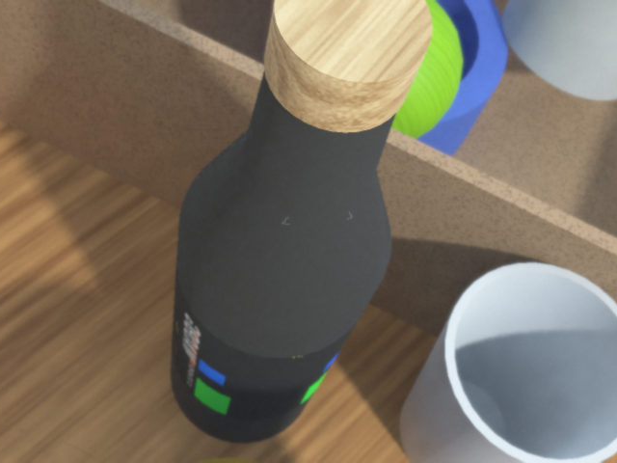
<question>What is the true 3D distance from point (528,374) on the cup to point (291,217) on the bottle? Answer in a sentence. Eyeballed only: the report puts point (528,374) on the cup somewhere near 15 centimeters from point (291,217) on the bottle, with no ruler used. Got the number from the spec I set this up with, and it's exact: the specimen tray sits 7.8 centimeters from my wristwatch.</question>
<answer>The 3D distance between point (528,374) on the cup and point (291,217) on the bottle comes to 18.1 centimeters.</answer>
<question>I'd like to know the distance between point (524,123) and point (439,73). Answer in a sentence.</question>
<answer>Going straight from point (524,123) to point (439,73) covers 13.9 centimeters.</answer>
